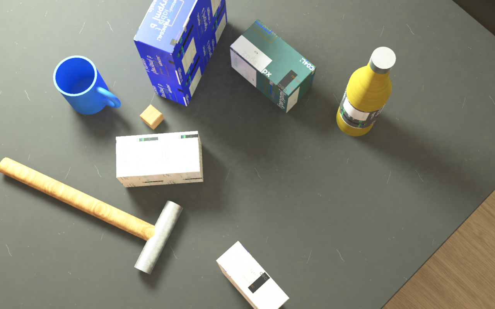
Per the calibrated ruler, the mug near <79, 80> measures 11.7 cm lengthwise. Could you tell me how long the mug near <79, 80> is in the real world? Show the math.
True size = 11.7 cm (your figure)
So the length is 11.7 cm.
